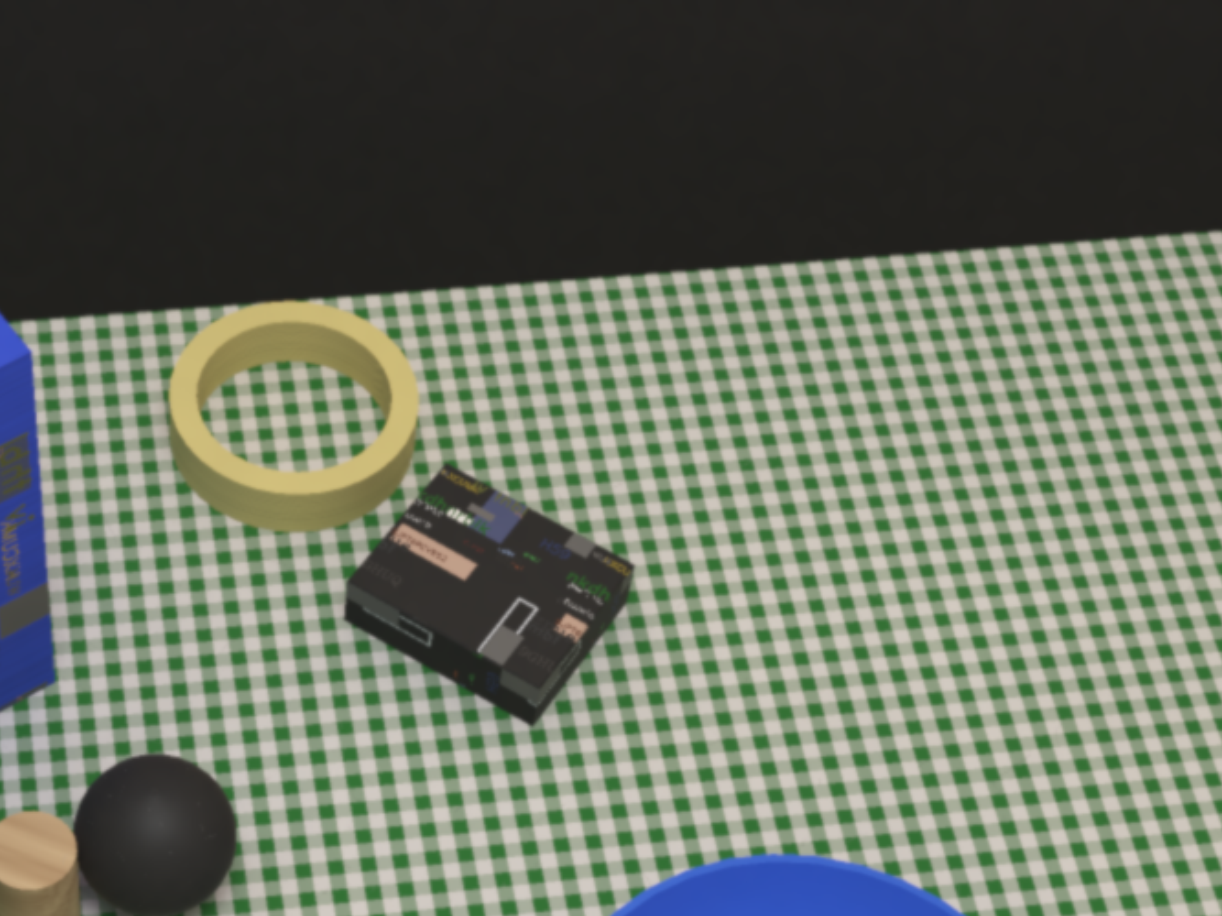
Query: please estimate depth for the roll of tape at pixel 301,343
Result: ~1119 millimeters.
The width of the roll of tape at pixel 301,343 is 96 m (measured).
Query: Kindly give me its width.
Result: Roughly 96 millimeters. The 96 m figure must have the wrong number or unit.
